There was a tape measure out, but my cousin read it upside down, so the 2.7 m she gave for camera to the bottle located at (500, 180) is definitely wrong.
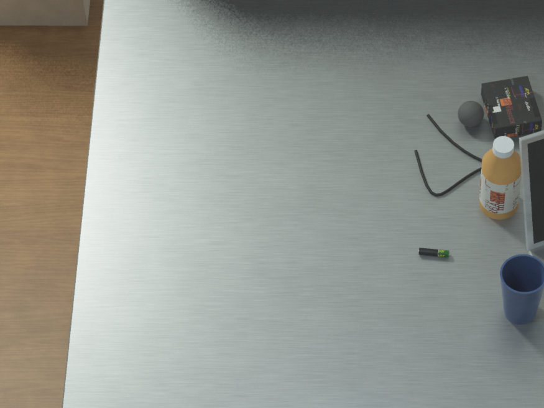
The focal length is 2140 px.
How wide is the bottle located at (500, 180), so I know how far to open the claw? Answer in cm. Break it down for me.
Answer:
Depth ≈ 308.6 cm
Edges: (480, 176), (520, 179)
Size in pixels = sqrt((520 - 480)^2 + (179 - 176)^2) = 40 px
Physical size = depth * size in pixels / focal length = 308.6 * 40 / 2140 = 5.8 cm
